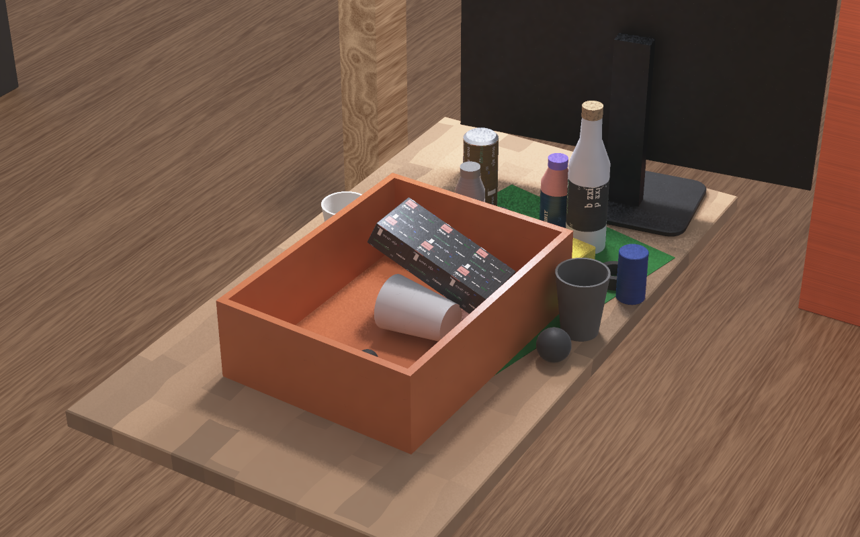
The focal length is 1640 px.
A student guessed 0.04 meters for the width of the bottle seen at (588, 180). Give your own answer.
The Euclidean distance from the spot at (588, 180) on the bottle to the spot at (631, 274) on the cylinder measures 0.16 meters.
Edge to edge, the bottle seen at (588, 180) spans 0.06 meters.
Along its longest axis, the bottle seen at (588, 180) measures 0.21 meters.
